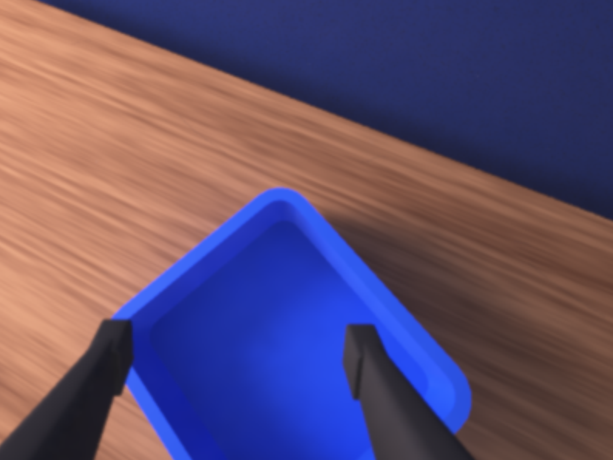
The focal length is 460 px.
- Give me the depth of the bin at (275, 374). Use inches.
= 12.1
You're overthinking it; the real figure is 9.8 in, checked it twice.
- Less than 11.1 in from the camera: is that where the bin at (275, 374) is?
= yep
